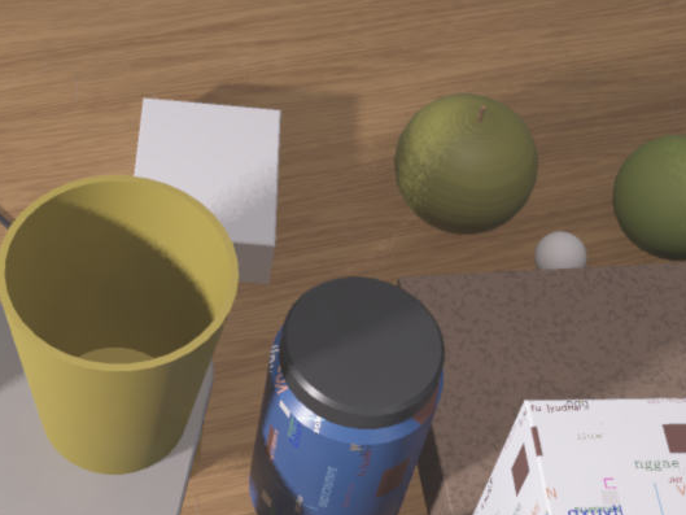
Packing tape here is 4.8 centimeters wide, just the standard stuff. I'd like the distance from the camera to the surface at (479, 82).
87.7 centimeters
